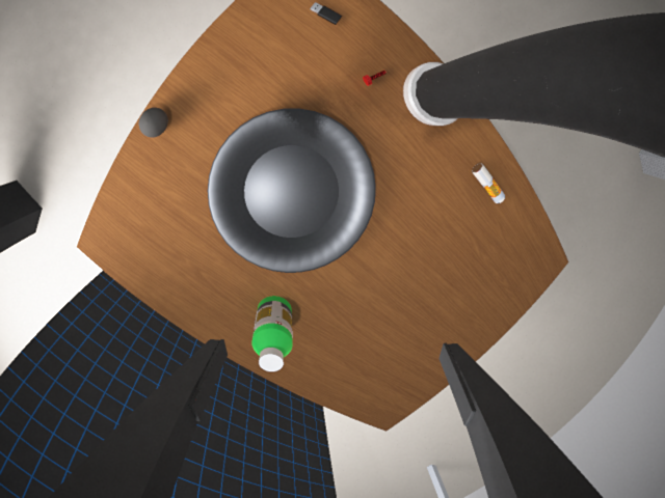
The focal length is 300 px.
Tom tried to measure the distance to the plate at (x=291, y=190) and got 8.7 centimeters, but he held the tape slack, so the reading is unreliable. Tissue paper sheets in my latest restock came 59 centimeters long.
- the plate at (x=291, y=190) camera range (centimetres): 38.3
